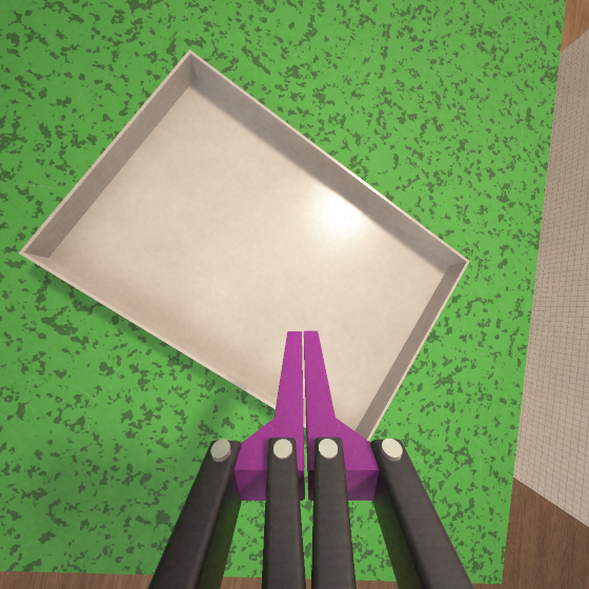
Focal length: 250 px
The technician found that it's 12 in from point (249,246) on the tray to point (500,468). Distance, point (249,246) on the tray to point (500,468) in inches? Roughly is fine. 12 in
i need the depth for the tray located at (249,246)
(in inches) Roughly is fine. approximately 8 in
